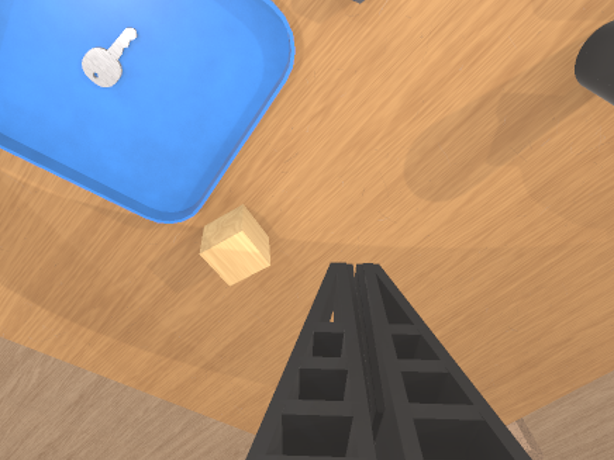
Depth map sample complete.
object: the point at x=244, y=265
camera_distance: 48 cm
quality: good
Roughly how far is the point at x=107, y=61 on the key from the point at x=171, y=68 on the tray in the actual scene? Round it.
6 cm.
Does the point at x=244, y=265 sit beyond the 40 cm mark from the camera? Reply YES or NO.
YES.
